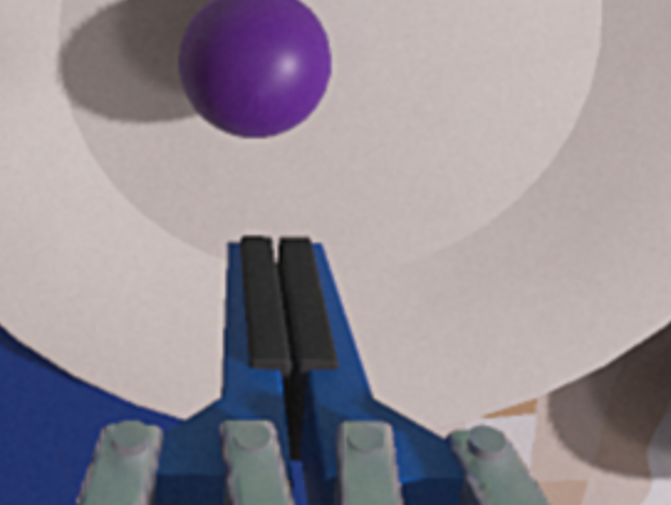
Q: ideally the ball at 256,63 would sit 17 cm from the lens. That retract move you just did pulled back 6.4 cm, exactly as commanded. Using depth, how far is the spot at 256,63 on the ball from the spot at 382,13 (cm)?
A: about 5.1 centimetres
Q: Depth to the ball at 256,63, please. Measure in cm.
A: about 19.9 centimetres
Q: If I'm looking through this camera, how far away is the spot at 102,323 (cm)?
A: about 27.7 centimetres
